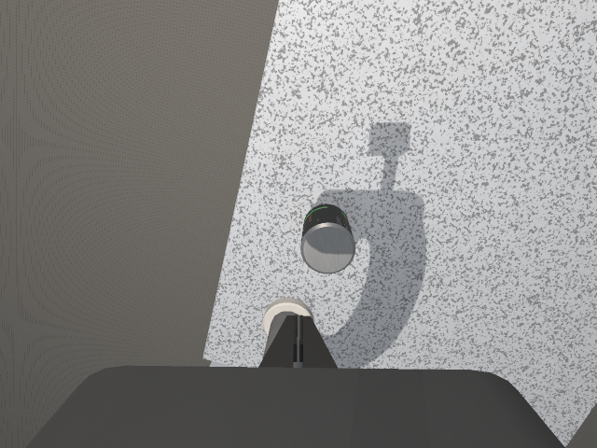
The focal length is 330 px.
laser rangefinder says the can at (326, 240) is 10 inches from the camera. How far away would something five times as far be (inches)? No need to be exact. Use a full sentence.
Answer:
That would be 50 inches.
